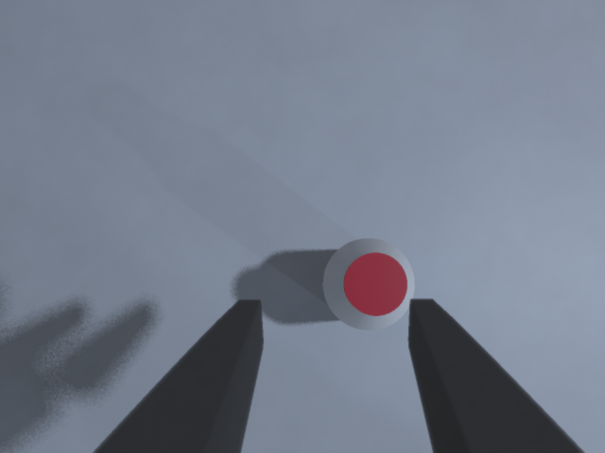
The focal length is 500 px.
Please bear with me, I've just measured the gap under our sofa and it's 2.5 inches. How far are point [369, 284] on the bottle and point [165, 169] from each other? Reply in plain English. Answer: It comes to 8.2 inches.
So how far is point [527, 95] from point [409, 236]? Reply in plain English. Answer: Around 5.6 inches, point to point.
